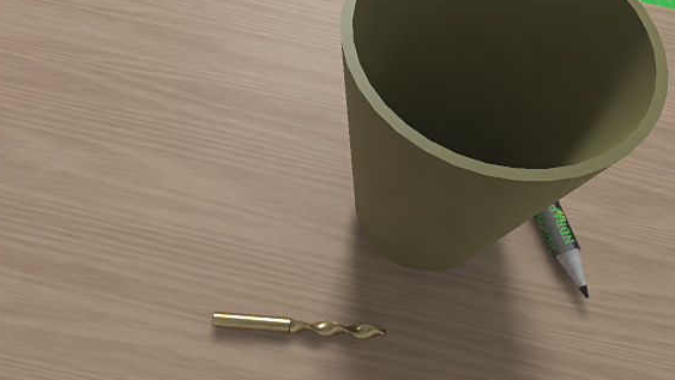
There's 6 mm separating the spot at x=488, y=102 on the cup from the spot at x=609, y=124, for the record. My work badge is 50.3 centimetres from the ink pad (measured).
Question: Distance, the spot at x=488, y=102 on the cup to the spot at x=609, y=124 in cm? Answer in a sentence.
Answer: About 6 centimetres, going by the photo. Is 6 mm a typo?

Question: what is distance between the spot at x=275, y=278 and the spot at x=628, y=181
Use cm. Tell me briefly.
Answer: They're about 16.1 centimetres apart.

